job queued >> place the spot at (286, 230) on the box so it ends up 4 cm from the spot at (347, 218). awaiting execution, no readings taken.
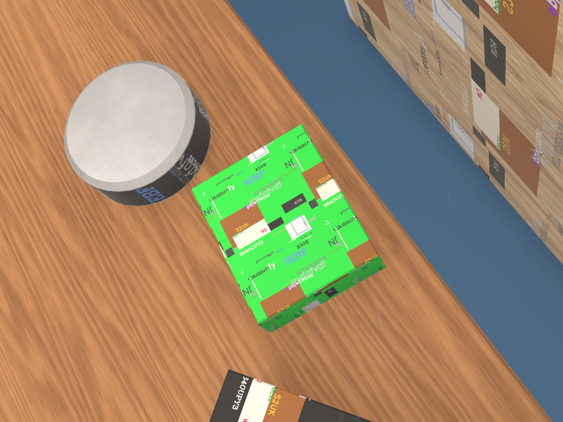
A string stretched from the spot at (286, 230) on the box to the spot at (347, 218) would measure 3 cm.
